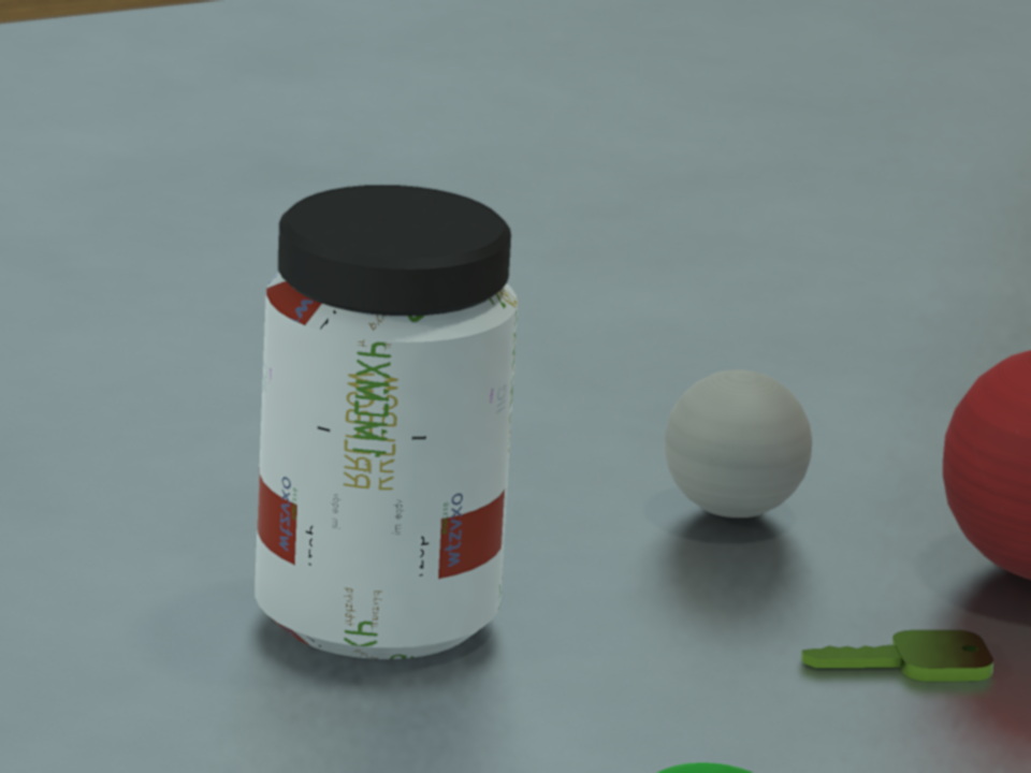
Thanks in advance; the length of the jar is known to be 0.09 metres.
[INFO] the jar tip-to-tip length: 0.09 metres
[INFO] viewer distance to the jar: 0.92 metres
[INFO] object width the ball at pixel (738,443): 0.03 metres
